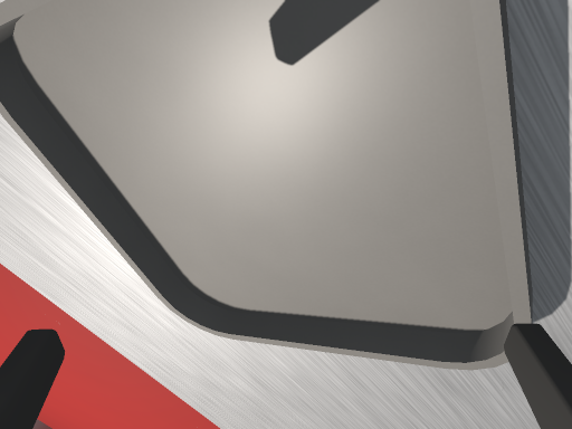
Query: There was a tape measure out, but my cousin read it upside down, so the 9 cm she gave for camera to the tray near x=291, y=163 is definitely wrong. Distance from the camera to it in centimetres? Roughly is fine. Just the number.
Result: 13
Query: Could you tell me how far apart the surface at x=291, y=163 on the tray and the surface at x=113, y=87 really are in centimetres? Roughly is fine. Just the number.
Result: 6
